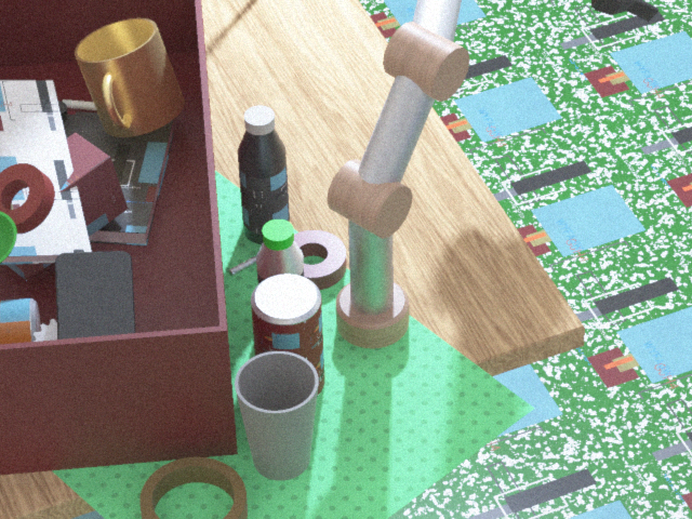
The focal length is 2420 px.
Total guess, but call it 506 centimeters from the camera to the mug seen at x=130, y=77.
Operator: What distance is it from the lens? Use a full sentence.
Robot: The camera sees the mug seen at x=130, y=77 at a depth of 251 centimeters.
